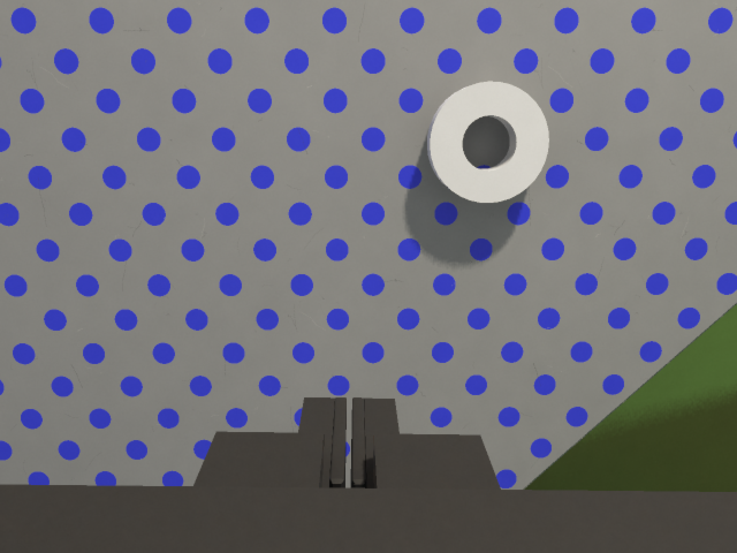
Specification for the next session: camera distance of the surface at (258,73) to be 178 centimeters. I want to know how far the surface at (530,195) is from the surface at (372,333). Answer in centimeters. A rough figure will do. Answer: About 13 centimeters.
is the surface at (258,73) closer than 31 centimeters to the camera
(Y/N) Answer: N.
